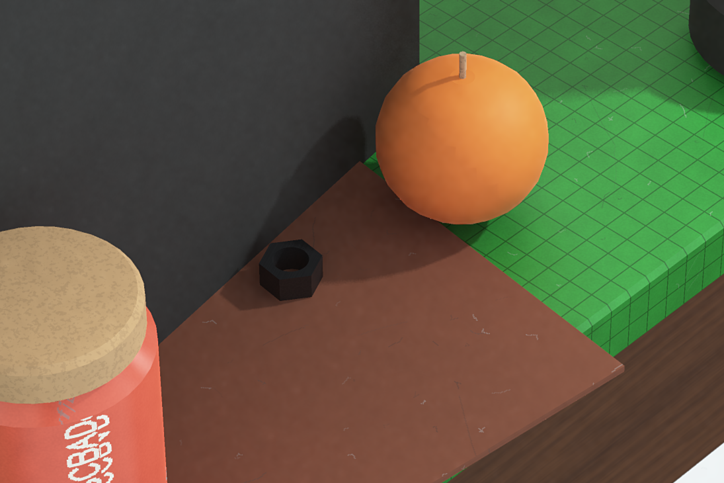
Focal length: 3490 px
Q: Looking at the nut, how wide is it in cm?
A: 2 cm
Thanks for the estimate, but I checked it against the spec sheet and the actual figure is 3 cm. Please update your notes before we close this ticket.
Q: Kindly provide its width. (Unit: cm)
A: 3 cm
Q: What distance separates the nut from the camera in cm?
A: 168 cm
